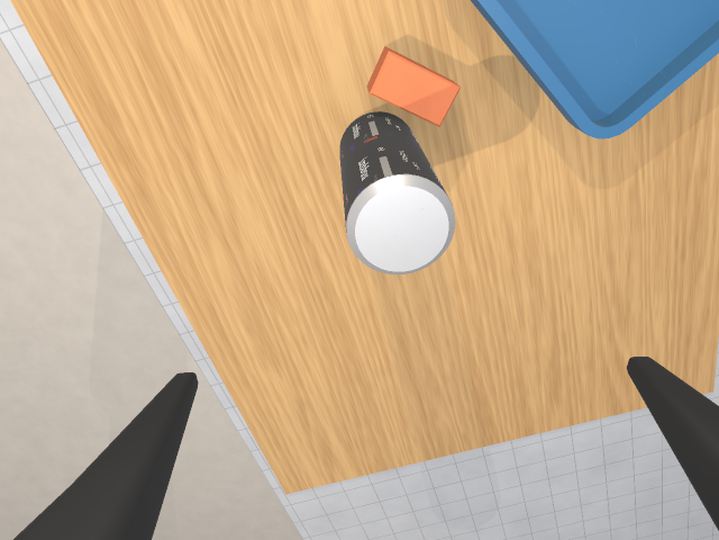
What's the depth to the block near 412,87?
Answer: About 31.7 cm.
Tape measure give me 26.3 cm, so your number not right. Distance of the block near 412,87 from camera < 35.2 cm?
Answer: Yes.
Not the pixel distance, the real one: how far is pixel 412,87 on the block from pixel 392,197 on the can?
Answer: About 9.5 cm.
